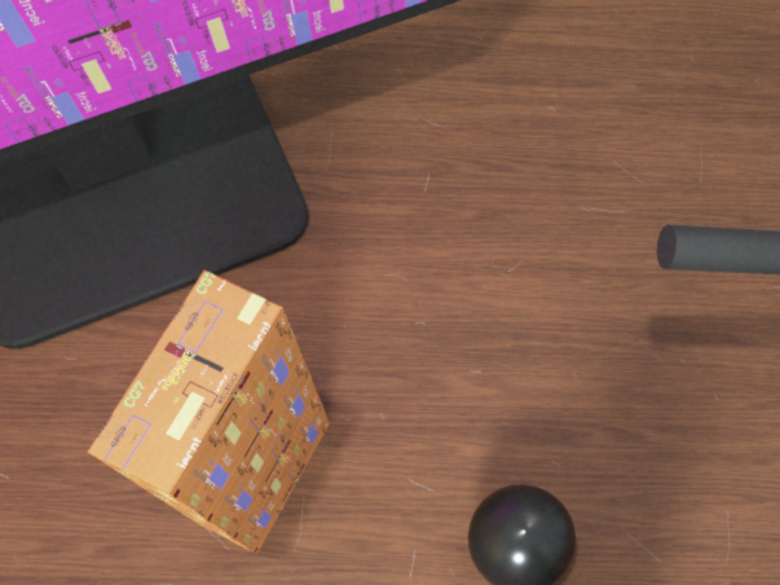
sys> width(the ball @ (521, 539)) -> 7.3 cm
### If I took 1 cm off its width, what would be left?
6.3 cm.

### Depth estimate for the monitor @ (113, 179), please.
73.1 cm.

